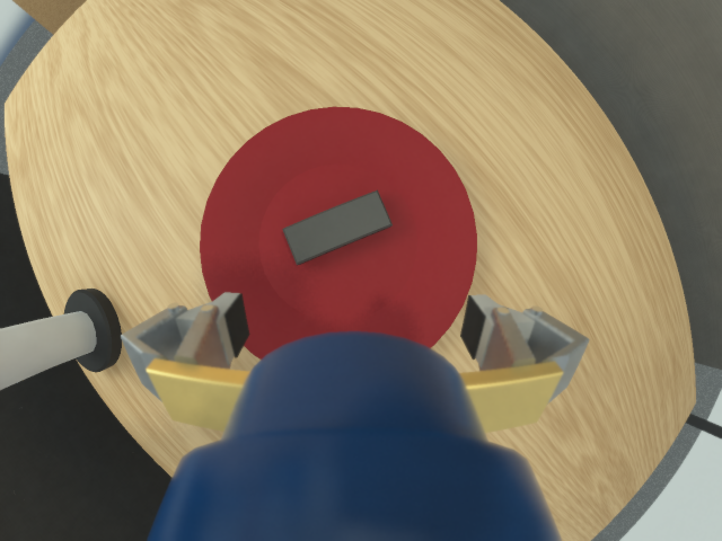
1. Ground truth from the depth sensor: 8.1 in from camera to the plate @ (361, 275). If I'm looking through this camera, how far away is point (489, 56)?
8.4 in
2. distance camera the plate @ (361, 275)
8.1 in
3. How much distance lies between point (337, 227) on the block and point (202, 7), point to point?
12.3 in
